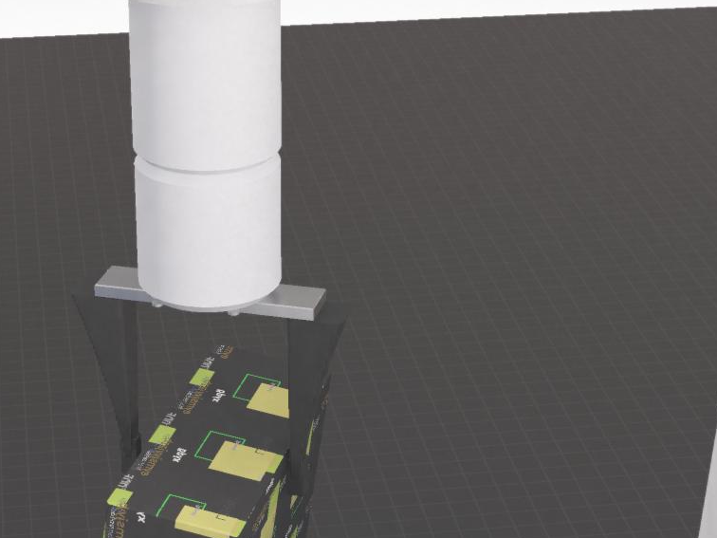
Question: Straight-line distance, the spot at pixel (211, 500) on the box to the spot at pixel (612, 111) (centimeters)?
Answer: 342.2 cm

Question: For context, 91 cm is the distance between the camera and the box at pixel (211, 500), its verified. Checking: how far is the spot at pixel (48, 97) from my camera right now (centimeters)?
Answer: 431.8 cm

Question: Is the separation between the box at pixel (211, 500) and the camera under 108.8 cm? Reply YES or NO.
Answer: YES

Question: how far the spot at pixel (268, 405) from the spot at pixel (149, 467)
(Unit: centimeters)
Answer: 8.3 cm

